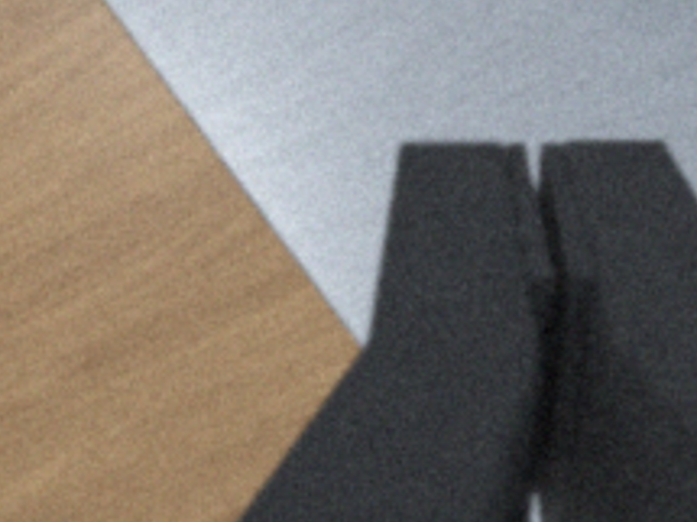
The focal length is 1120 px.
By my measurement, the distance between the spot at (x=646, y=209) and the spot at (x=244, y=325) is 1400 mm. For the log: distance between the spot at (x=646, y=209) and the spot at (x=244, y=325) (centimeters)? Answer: 140cm
